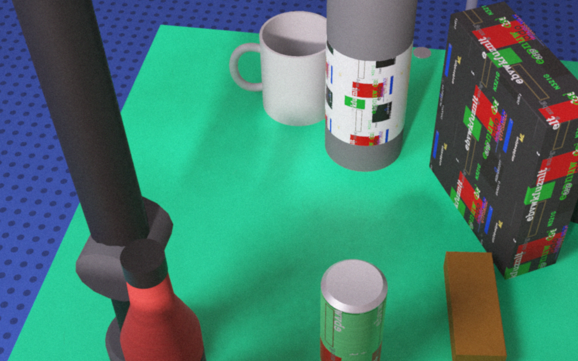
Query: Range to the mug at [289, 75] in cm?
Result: around 94 cm
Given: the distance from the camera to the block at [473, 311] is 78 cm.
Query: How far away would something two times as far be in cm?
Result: 156 cm
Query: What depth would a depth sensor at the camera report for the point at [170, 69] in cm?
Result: around 107.2 cm
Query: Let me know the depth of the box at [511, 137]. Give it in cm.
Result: around 74.6 cm
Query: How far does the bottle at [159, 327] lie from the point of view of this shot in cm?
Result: around 60.1 cm
